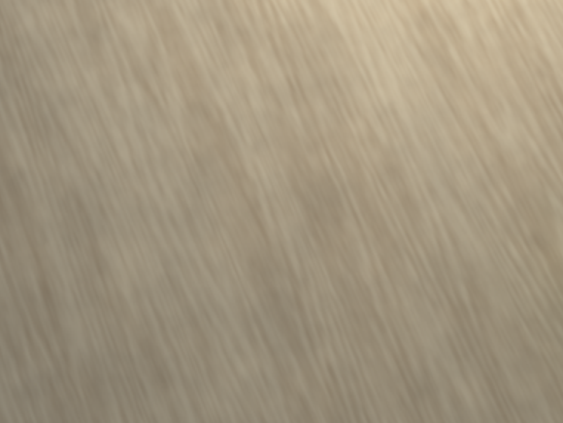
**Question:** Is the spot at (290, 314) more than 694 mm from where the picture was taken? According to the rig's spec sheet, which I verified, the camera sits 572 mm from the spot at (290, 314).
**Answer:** No

